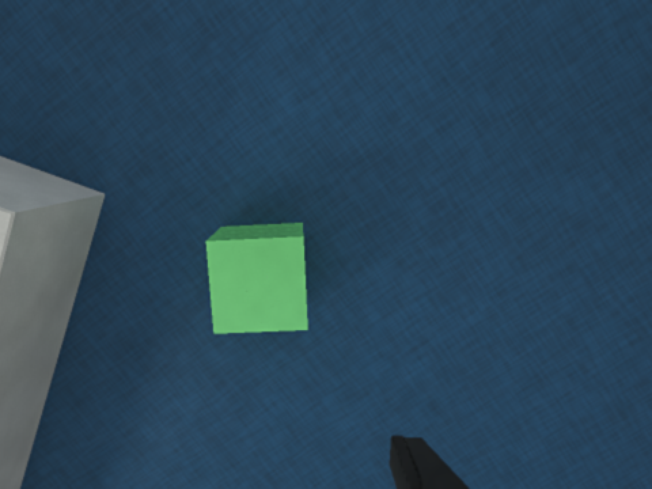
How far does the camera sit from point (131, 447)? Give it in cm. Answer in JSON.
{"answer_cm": 24.1}

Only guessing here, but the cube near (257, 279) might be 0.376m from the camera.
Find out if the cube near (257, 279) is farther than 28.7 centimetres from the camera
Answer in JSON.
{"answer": false}

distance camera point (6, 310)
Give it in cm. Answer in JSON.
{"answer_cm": 16.1}

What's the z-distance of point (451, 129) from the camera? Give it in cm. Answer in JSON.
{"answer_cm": 22.1}

